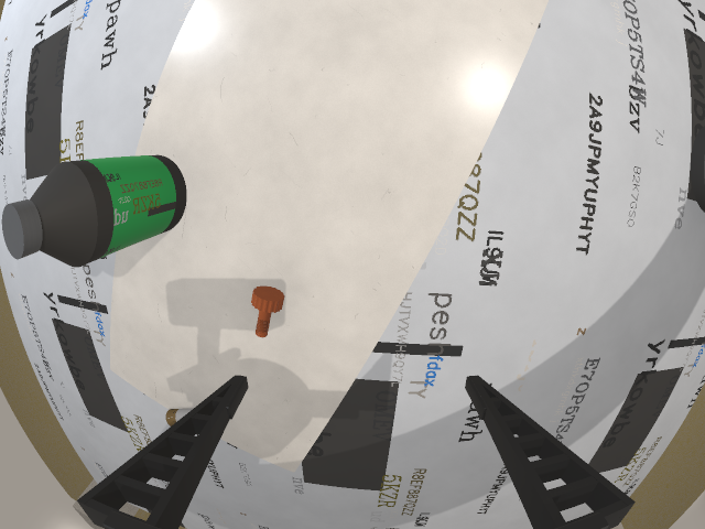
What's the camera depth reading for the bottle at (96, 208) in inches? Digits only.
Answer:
5.5
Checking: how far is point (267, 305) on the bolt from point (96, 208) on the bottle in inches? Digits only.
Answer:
5.2
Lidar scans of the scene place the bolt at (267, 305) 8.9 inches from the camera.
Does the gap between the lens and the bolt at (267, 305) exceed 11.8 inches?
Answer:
No
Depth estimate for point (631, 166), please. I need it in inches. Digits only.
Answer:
7.3
